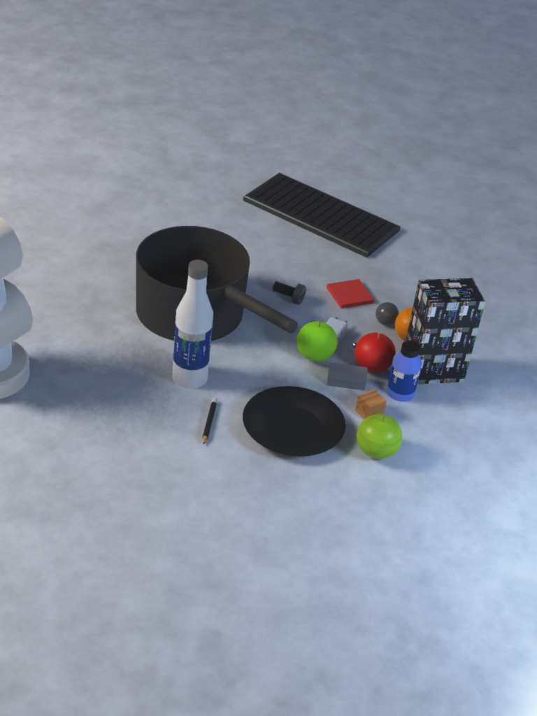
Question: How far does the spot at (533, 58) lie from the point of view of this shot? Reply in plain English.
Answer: The camera is 3.2 meters from the spot at (533, 58).

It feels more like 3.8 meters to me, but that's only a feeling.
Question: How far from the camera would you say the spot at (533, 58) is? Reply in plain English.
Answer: Depth: 3.2 meters.

